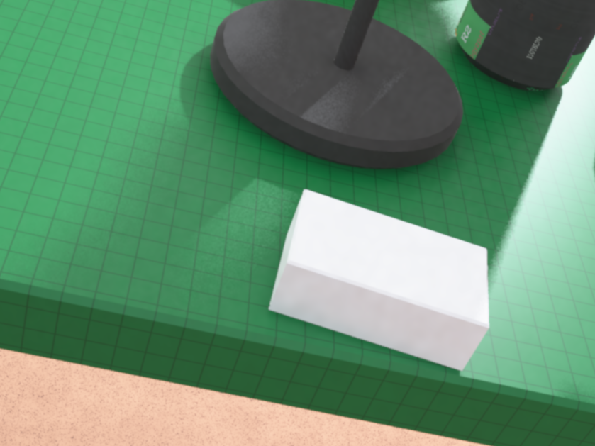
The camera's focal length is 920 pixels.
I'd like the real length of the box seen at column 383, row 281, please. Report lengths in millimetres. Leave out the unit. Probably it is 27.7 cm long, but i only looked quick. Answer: 65
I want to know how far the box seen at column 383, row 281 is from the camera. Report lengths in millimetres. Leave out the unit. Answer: 277
